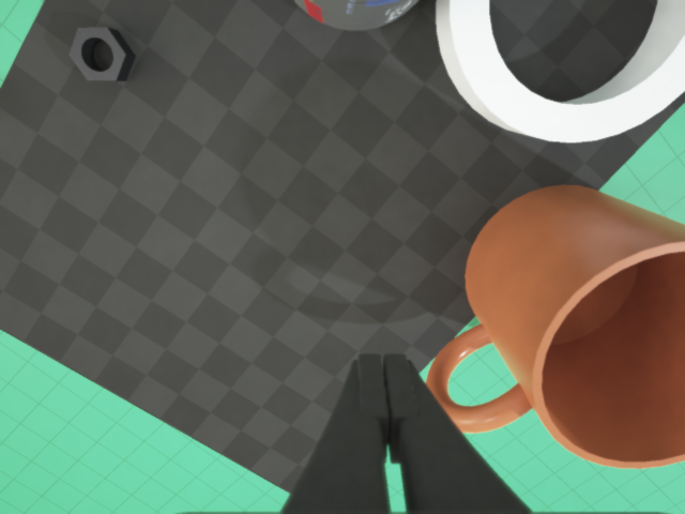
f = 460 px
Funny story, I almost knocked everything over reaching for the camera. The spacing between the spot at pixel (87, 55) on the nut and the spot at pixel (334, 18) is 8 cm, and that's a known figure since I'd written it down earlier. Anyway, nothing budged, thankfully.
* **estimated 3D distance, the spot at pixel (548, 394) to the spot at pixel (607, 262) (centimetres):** 6
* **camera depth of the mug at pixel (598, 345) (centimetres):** 17
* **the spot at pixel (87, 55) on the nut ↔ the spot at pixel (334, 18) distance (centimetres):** 8
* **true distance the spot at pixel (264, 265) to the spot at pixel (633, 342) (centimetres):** 14
